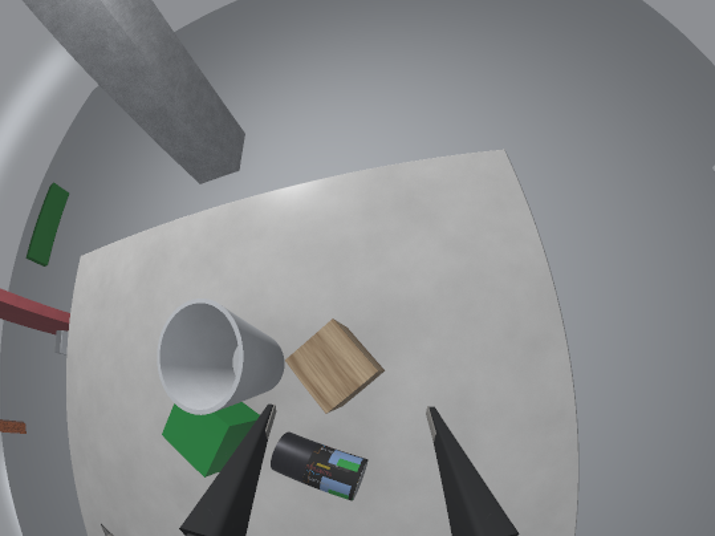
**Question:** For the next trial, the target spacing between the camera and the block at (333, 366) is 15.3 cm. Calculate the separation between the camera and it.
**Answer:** 17.6 cm

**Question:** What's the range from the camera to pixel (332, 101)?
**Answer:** 140.7 cm

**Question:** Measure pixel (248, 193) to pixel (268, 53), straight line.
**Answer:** 134.3 cm

